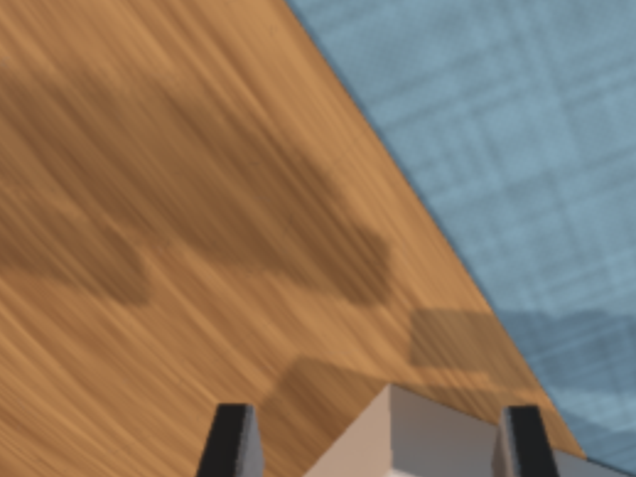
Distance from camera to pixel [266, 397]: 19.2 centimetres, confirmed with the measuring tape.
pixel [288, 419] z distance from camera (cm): 19.7
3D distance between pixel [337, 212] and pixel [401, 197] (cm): 1.5
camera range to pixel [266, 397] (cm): 19.2
